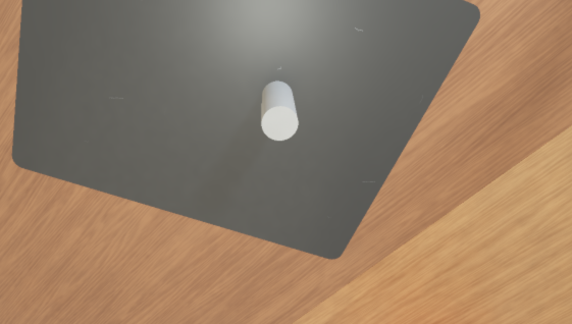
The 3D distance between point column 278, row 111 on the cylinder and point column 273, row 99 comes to 21 mm.
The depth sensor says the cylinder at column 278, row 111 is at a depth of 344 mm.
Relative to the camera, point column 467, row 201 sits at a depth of 1246 mm.
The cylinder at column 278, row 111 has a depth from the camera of 344 mm.
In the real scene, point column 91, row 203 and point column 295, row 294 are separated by 283 mm, point to point.
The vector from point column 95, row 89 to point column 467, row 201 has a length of 1126 mm.
